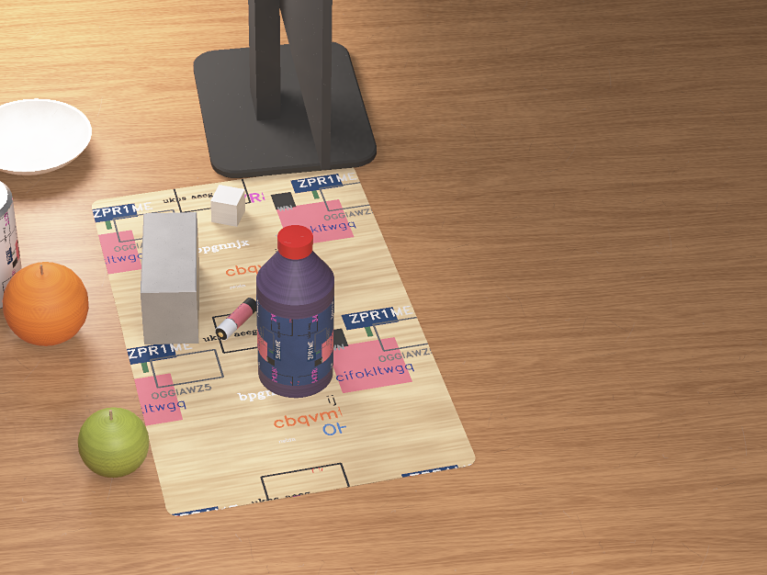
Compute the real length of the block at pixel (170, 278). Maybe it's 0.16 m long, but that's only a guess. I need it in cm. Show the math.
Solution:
Distance ≈ 175.3 cm
Edge pixels: (169, 213), (169, 343)
Size in pixels = 343 - 213 = 130 px
Focal length ≈ 1910 px
Real size = distance * size in pixels / focal length = 175.3 * 130 / 1910 = 11.9 cm
